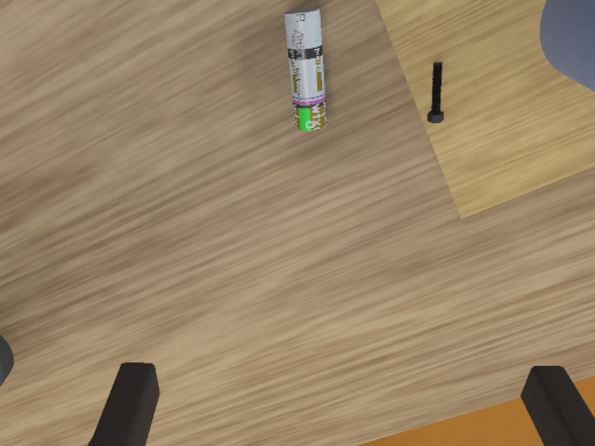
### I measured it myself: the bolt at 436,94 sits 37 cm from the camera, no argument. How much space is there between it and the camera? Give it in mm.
370 mm

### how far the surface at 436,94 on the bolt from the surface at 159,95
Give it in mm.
216 mm

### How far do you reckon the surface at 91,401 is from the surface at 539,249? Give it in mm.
520 mm

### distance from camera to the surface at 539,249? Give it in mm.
452 mm

